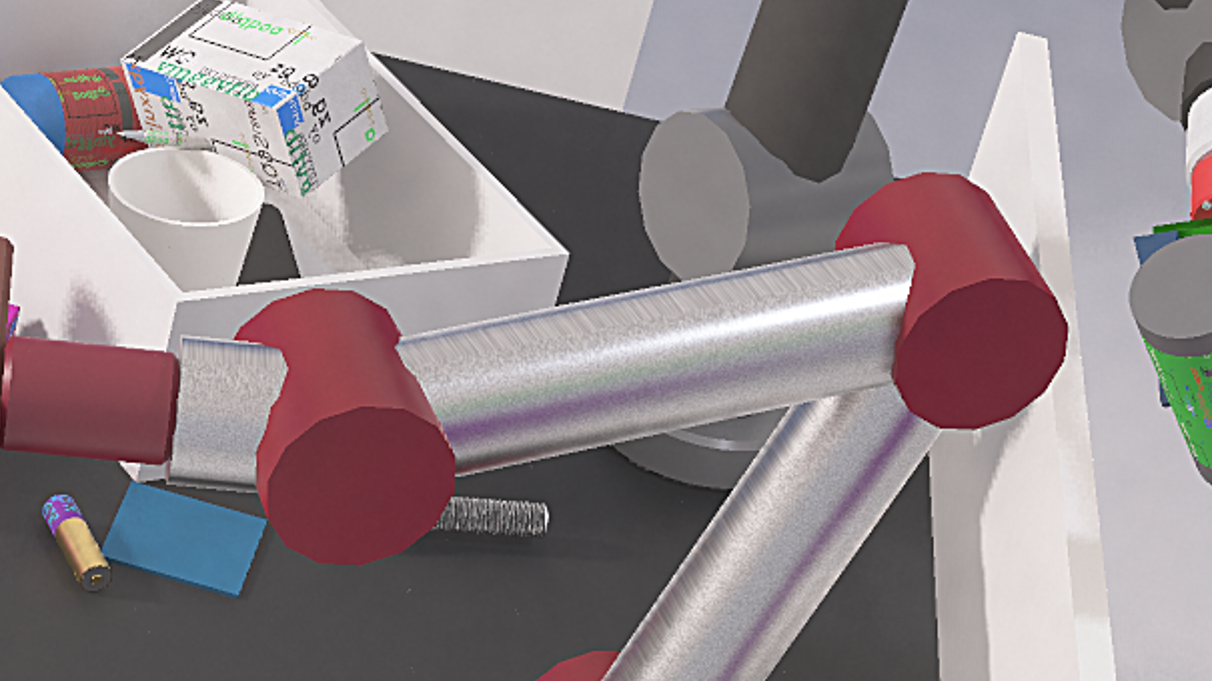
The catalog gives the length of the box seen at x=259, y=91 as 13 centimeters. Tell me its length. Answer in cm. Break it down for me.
True size = 13.0 cm, as given
There's nothing to calculate: the length is 13.0 cm.
